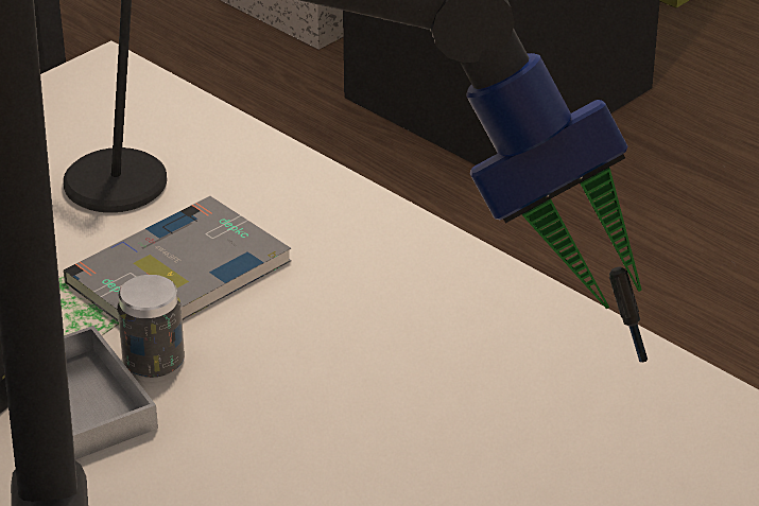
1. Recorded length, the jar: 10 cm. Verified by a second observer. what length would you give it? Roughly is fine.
10 cm
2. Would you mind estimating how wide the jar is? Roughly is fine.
6 cm
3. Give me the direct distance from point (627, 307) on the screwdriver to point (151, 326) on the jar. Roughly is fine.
50 cm
